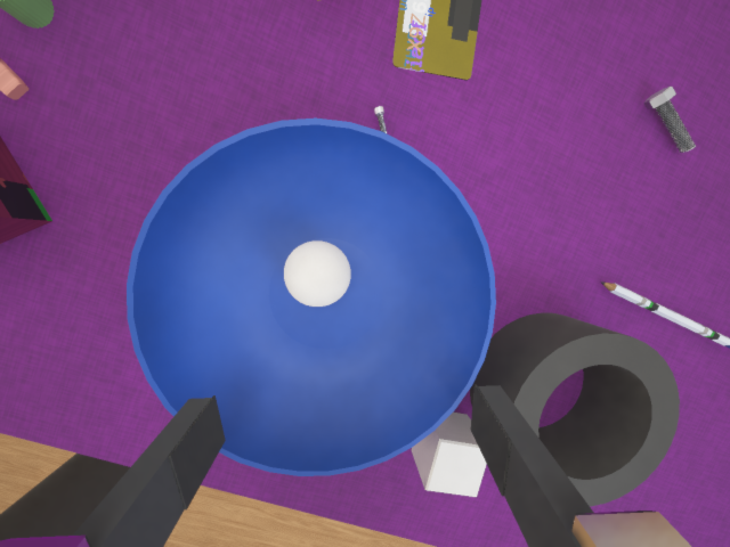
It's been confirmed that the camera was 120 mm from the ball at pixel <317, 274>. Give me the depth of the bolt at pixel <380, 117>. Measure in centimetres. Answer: 14.7 cm
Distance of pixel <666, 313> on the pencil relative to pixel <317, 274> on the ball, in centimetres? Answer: 22.6 cm
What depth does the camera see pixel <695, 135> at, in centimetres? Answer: 16.9 cm
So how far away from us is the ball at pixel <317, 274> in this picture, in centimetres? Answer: 12 cm
